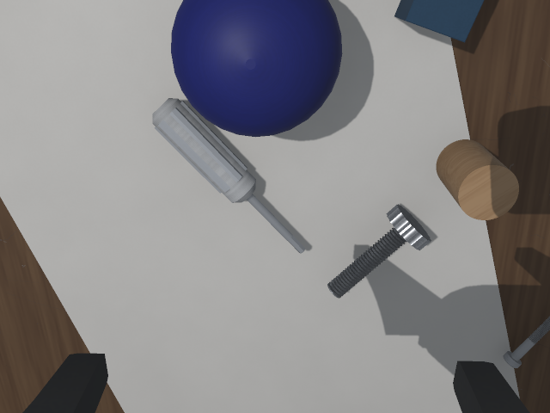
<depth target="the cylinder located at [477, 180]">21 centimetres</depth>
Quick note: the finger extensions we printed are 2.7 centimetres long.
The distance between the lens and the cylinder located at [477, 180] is 21 centimetres.
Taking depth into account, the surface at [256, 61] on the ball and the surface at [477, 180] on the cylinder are 10.3 centimetres apart.
